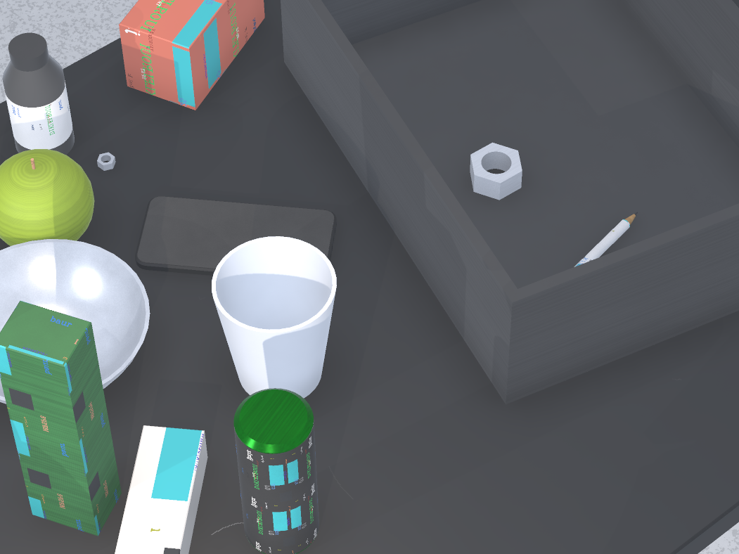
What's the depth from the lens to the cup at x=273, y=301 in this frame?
1.62 m
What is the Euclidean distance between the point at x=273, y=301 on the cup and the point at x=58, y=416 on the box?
0.24 m
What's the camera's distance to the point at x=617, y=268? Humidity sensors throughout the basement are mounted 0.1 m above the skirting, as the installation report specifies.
1.54 m
